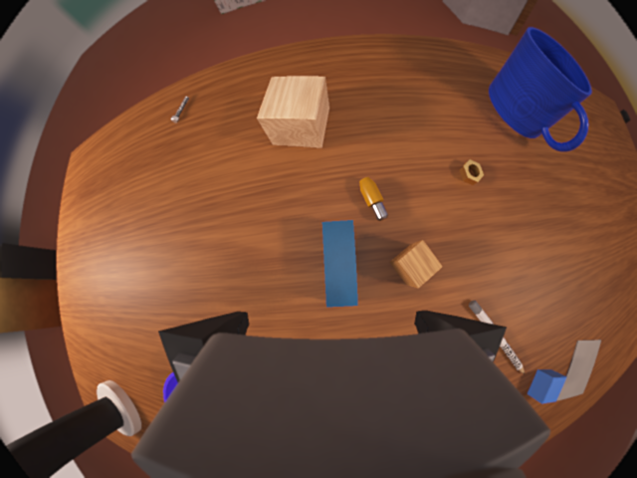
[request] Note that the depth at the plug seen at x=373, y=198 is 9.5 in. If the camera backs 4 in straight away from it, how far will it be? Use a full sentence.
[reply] That would be 13.5 in.
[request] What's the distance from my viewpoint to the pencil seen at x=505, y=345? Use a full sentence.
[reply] The depth at the pencil seen at x=505, y=345 is 8.2 in.
